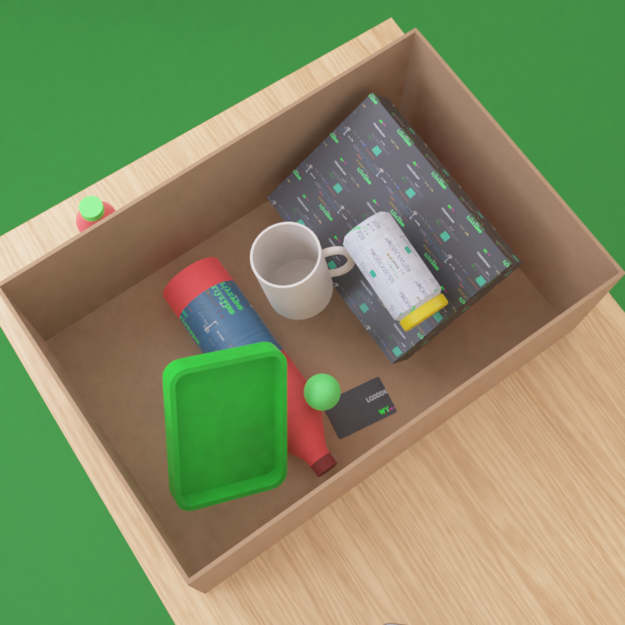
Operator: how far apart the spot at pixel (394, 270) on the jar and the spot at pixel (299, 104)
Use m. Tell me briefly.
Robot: 0.239 m or so.
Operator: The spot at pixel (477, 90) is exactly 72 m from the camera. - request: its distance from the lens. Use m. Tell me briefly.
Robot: That 72 m doesn't fit this picture. I'd estimate 2.519 m.
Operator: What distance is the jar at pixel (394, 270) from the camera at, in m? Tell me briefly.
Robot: The depth is 1.136 m.
